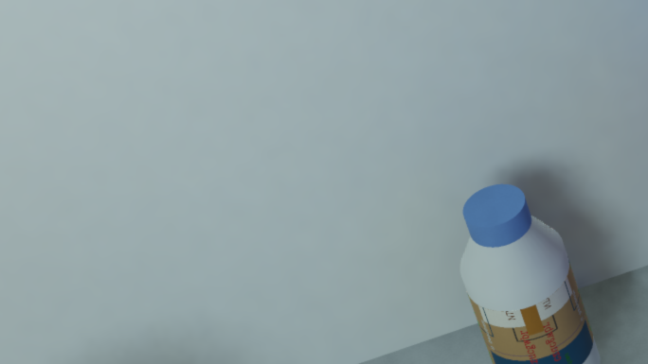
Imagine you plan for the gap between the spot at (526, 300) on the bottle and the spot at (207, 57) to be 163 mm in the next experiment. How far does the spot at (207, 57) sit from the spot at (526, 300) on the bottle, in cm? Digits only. 18.8
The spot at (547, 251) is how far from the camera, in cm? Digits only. 110.8
